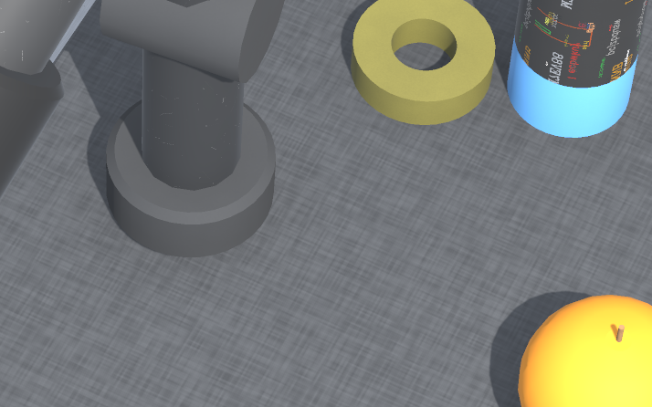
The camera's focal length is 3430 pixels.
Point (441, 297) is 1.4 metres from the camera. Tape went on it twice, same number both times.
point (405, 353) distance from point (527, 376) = 0.07 metres
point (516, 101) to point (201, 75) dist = 0.18 metres
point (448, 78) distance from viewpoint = 1.44 metres
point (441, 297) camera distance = 1.4 metres
